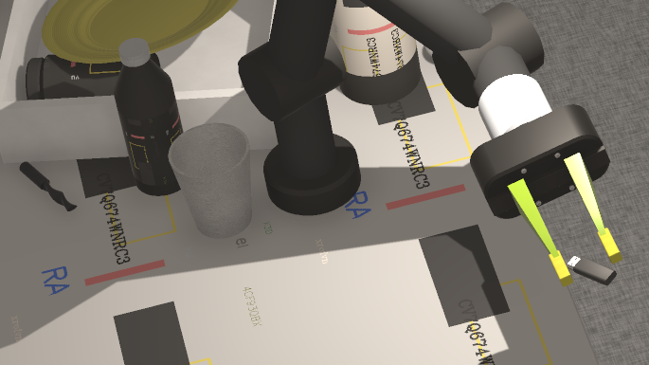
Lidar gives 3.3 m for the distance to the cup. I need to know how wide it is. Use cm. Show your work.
Distance from the camera: about 330.0 cm (from the question)
Edges: (183, 194), (249, 166)
Apparent size = sqrt((249 - 183)^2 + (194 - 166)^2) = 72 px
Focal length: about 3290 px
Real size = distance from the camera * apparent size / focal length = 330.0 * 72 / 3290 = 7.2 cm
